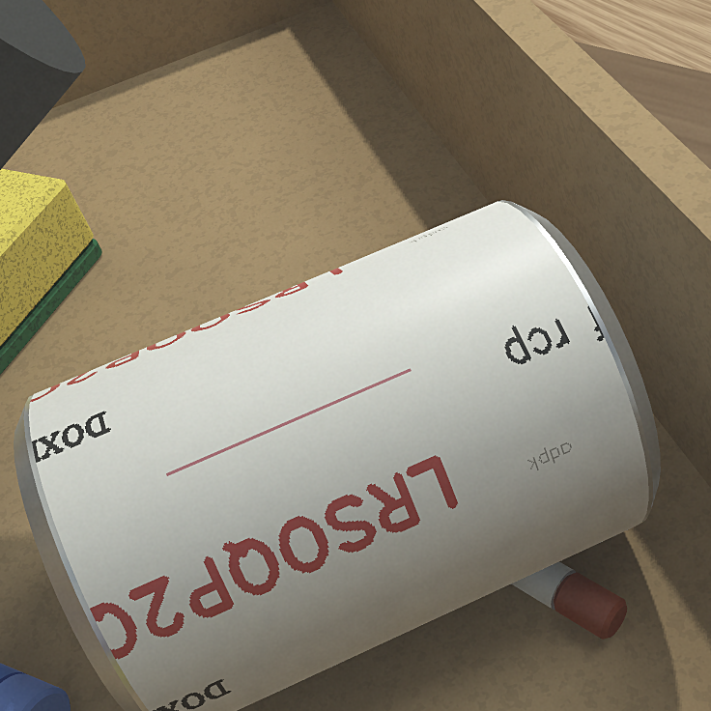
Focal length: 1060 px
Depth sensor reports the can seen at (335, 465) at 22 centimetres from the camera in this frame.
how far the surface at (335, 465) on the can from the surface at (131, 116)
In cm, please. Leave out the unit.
30

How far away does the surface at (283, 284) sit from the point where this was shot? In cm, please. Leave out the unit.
38

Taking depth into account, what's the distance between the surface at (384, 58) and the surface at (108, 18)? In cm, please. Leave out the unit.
13

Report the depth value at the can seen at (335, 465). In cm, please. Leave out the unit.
22

